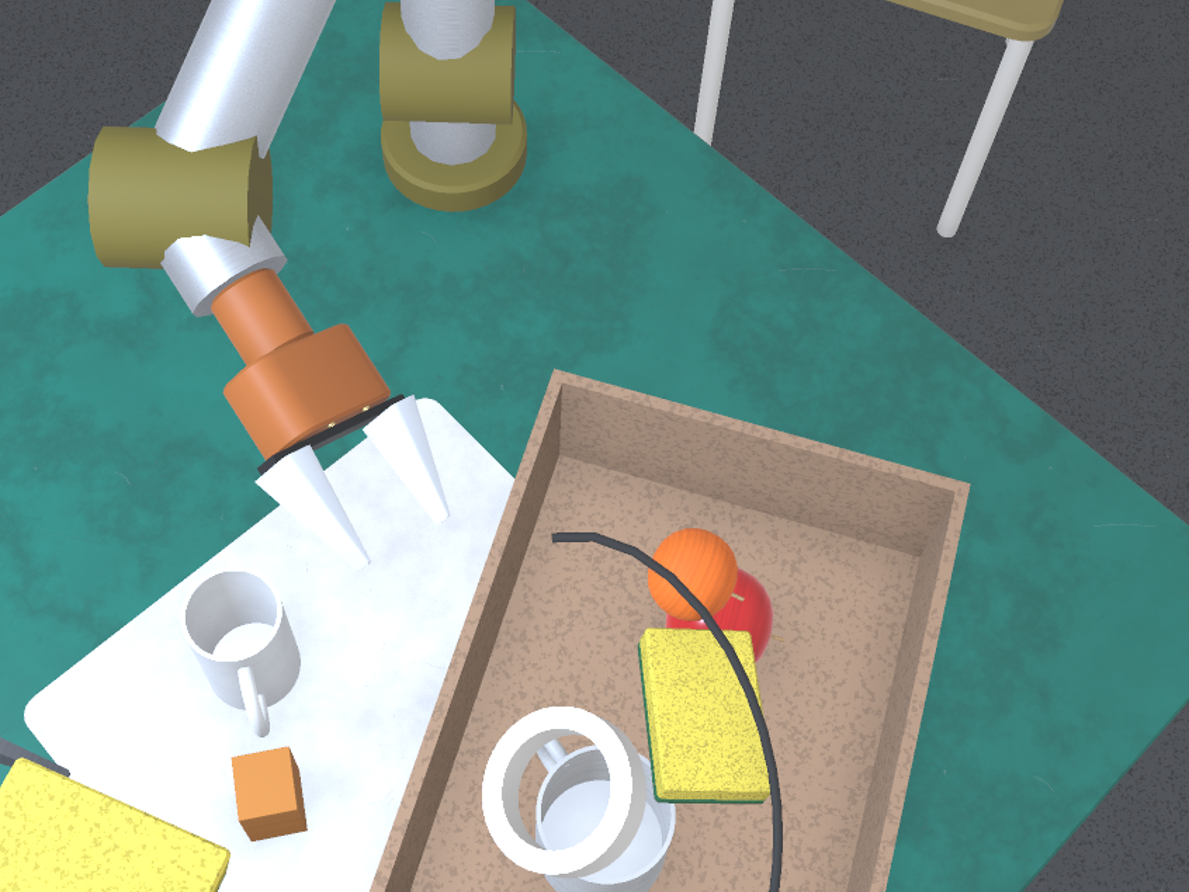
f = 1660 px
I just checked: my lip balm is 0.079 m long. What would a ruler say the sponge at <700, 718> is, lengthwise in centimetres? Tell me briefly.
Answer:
Roughly 11.6 centimeters at its longest.
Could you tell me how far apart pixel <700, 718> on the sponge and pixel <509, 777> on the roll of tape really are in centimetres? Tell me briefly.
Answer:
Somewhere around 12.9 centimeters.
